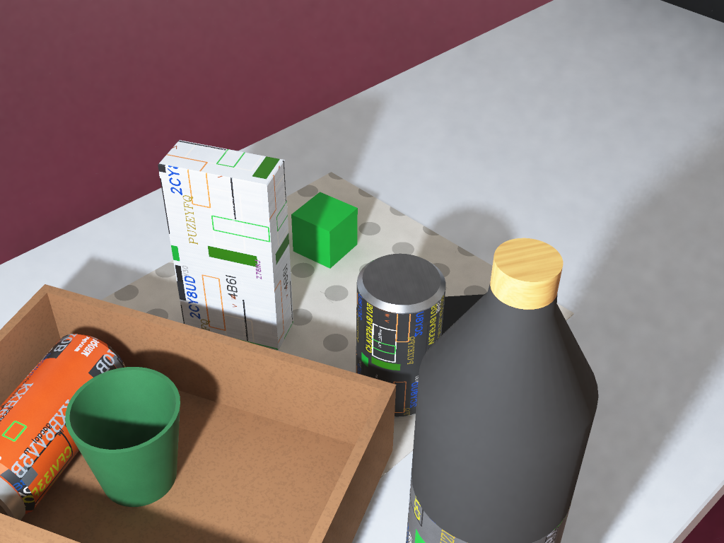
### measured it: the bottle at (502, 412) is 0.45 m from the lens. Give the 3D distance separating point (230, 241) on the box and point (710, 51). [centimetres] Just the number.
88.2

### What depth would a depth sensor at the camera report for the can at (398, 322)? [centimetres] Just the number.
71.7

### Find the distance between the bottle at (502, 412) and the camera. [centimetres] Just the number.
45

